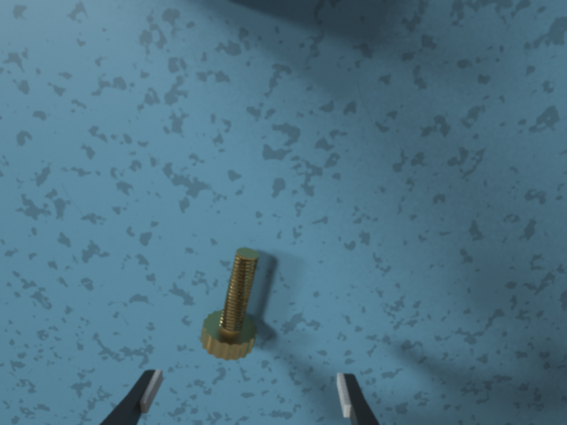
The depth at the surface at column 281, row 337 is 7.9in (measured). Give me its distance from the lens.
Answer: 7.9in
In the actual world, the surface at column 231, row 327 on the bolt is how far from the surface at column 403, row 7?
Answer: ~6.4in
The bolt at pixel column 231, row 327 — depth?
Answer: ~6.9in
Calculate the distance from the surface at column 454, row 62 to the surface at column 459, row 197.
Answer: ~2.4in
